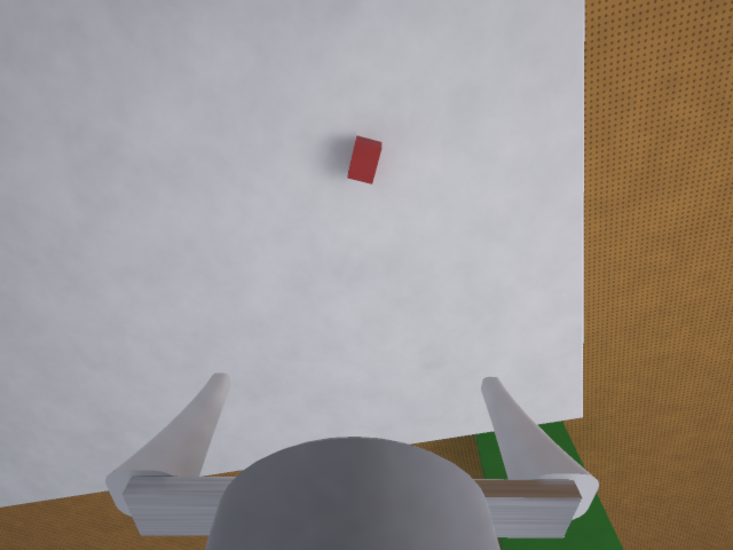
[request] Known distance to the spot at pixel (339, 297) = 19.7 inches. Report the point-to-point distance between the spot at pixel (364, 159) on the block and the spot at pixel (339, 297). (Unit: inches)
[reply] about 7 inches
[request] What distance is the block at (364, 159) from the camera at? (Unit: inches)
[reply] about 15.4 inches
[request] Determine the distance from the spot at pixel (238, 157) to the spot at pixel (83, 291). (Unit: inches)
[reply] about 10.7 inches
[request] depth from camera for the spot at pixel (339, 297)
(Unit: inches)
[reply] 19.7 inches
